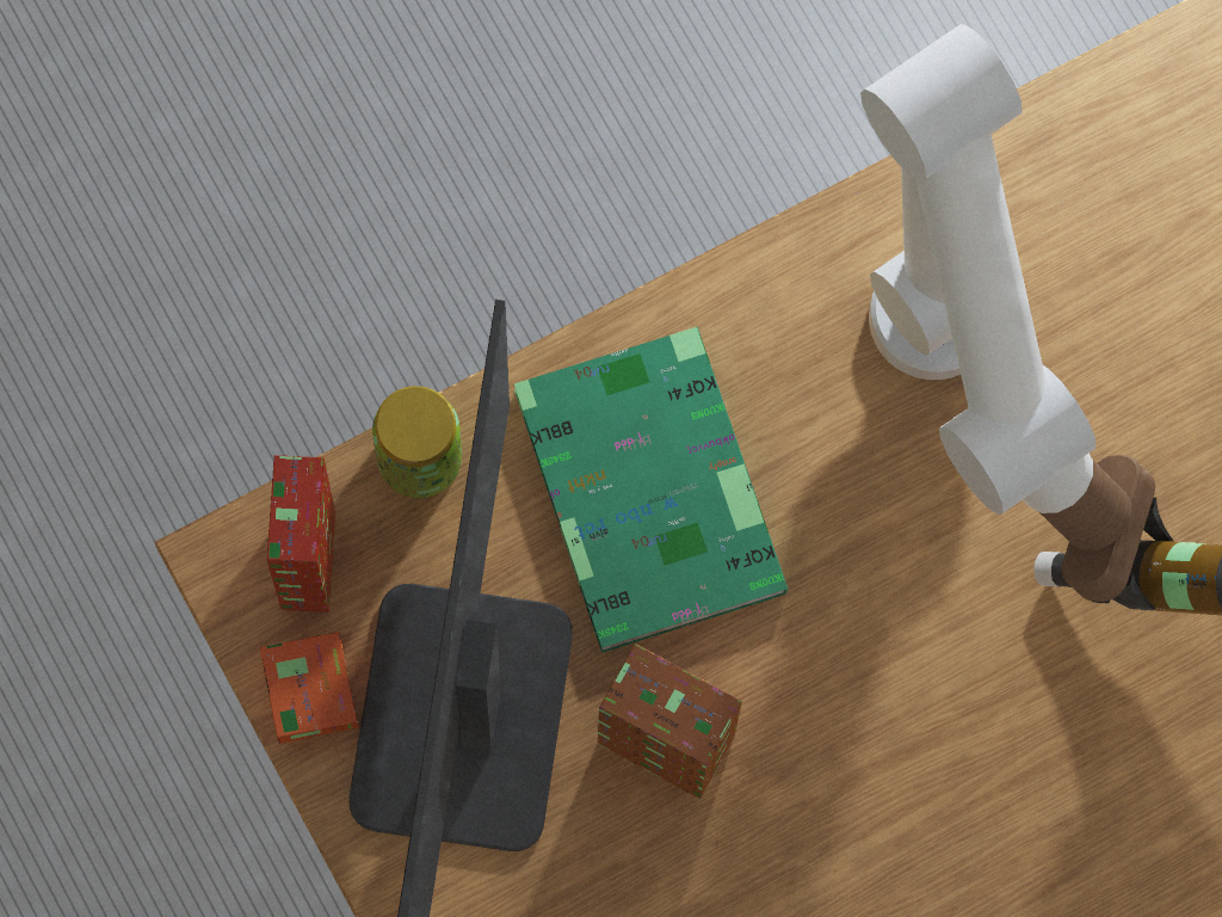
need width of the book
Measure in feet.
0.6 feet
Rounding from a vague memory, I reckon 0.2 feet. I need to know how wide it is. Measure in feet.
0.6 feet
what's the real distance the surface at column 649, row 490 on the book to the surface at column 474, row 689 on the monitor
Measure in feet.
1.2 feet
